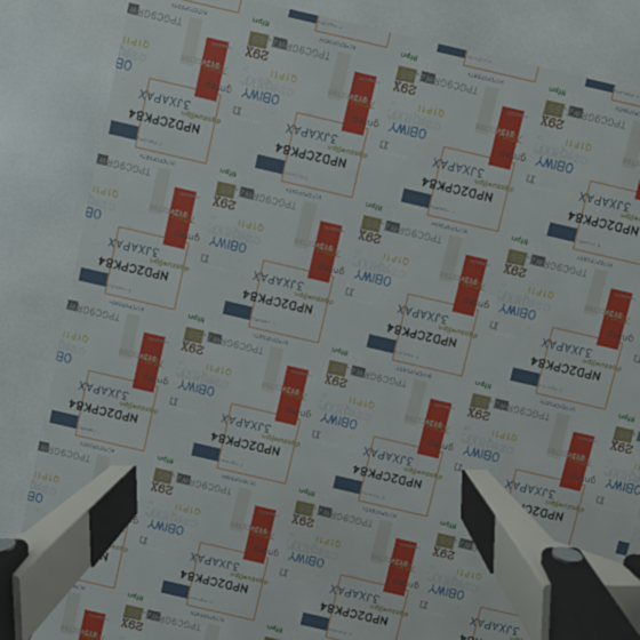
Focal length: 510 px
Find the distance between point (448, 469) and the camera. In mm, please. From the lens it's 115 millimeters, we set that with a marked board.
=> 115
